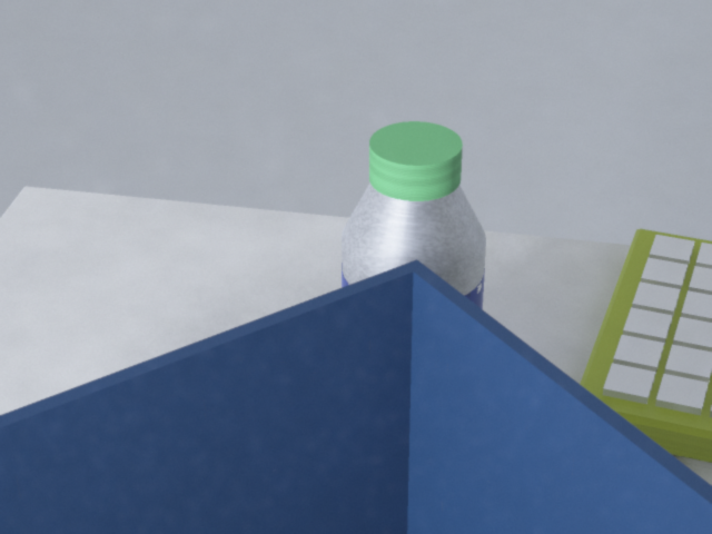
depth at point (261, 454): 39 cm.
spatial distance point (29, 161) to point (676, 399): 172 cm.
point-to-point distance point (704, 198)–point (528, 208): 25 cm.
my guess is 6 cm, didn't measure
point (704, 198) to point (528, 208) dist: 25 cm.
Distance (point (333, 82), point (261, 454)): 197 cm.
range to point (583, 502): 36 cm.
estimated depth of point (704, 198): 203 cm.
